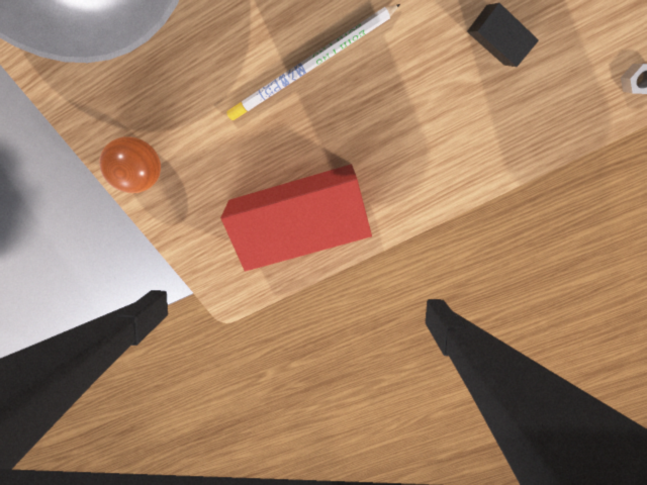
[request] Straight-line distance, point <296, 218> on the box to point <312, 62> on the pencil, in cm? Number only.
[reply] 10.8
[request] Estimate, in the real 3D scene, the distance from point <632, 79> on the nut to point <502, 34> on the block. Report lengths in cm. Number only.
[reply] 10.8
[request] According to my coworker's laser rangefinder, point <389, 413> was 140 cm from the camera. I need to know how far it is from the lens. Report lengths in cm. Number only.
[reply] 140
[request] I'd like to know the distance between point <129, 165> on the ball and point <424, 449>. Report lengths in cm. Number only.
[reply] 156.5
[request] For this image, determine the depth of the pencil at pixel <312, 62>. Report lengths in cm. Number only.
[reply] 26.5
